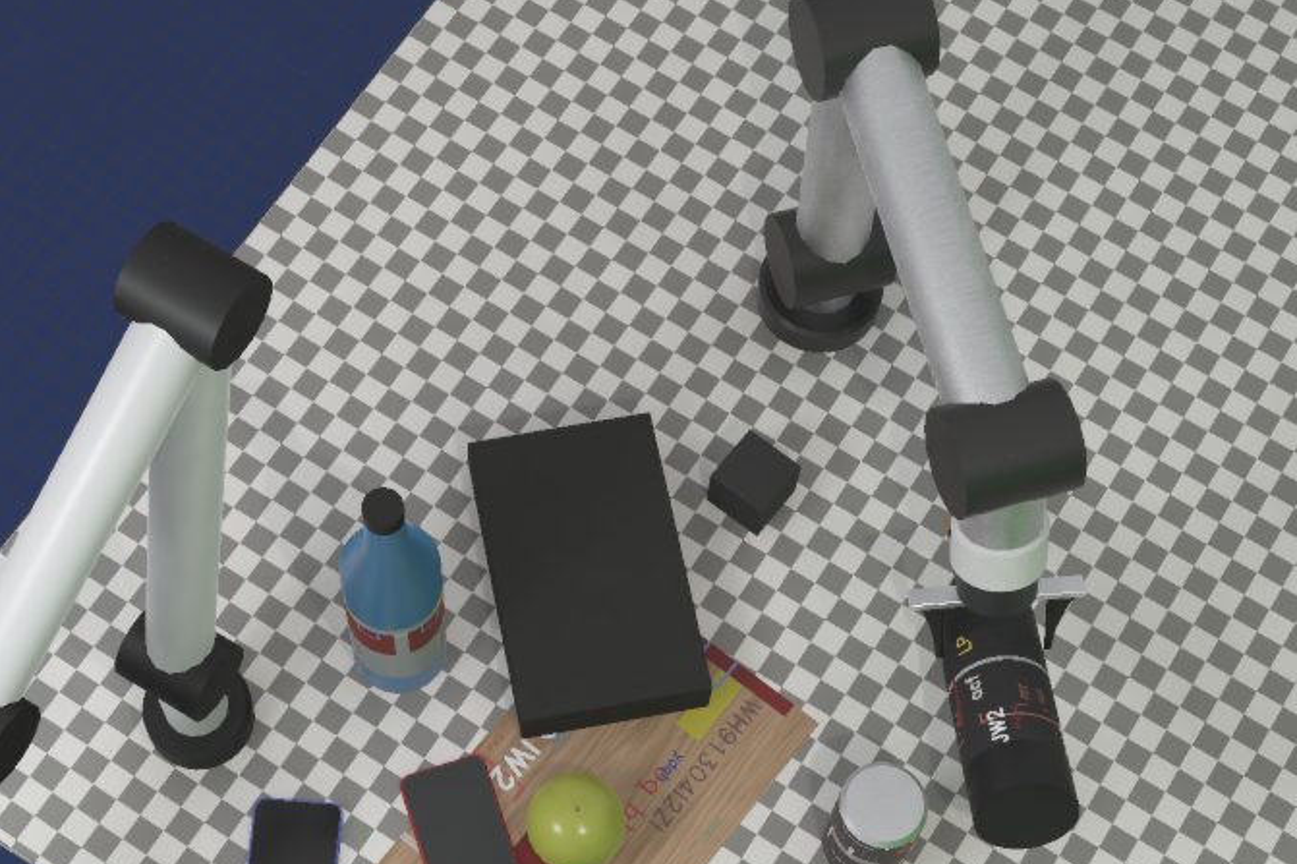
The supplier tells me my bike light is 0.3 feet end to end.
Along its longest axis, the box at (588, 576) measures 0.8 feet.
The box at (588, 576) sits 6.5 feet from the camera.
